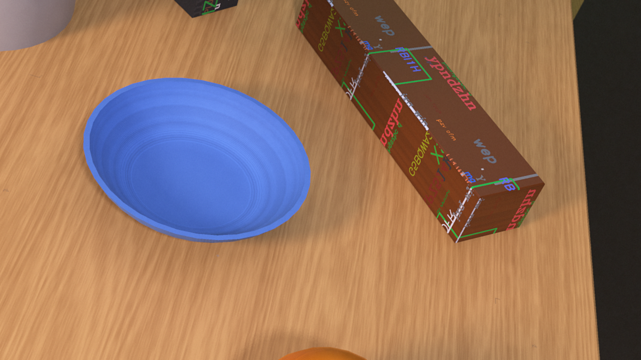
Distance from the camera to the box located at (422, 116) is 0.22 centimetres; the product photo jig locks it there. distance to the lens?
That 0.22 centimetres doesn't fit this picture. I'd estimate 61 centimetres.

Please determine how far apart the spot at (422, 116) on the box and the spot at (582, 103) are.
It's about 108.4 centimetres.

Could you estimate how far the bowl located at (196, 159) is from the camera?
About 58.3 centimetres from the camera.

